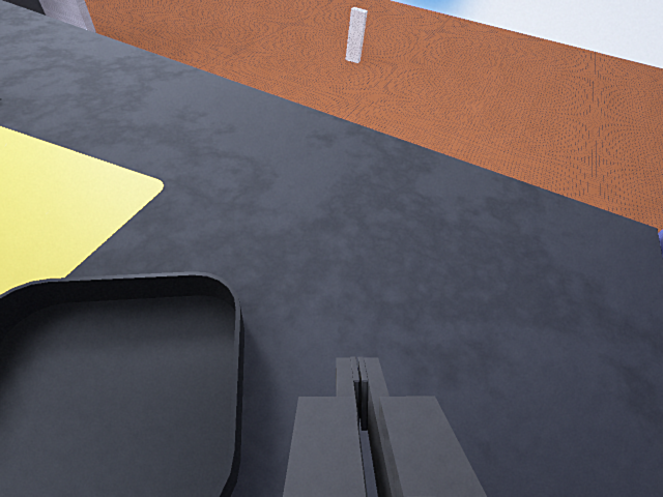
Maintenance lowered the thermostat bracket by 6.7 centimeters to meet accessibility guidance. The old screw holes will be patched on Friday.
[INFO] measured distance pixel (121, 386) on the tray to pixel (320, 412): 14.3 centimeters
